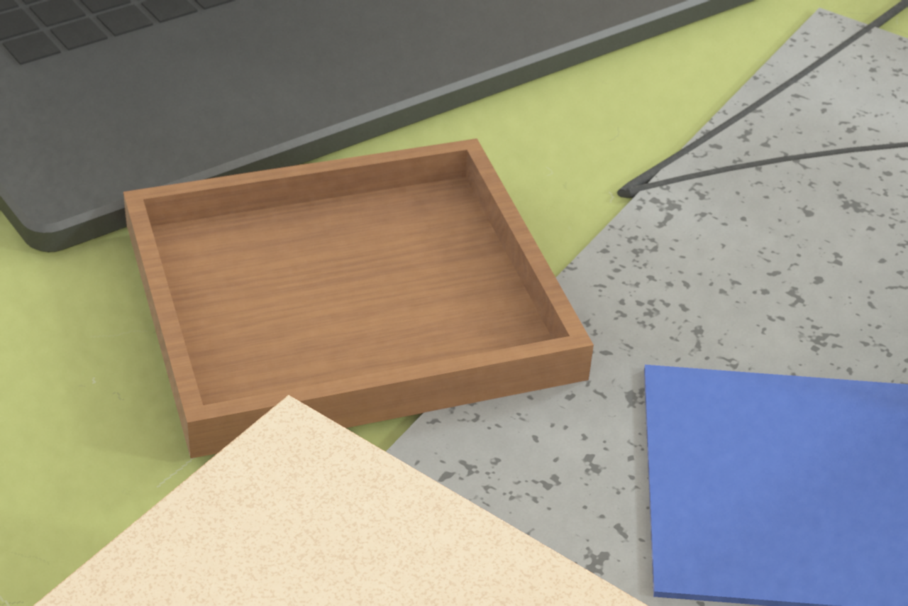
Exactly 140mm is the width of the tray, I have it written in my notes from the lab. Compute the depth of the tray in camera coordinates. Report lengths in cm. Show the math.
Physical size ≈ 14.0 cm (as stated)
Opposite edges: (153, 325), (540, 249)
Apparent size = √((540 - 153)² + (325 - 249)²) = 394 px
Focal length ≈ 1610 px
Distance = focal length · physical size / apparent size = 1610 · 14.0 / 394 = 57.2 cm
